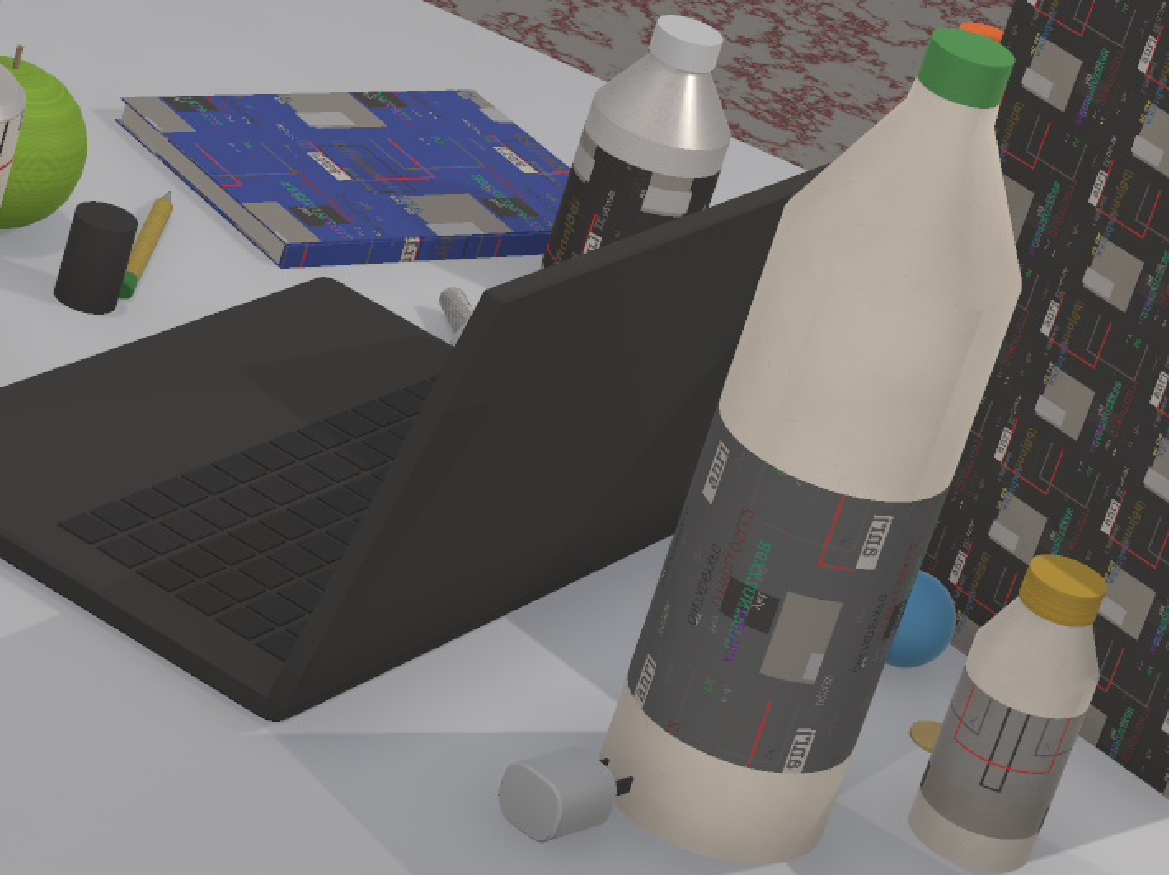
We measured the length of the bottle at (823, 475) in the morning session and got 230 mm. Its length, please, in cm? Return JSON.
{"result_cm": 23}
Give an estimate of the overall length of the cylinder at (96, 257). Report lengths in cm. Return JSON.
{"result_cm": 3}
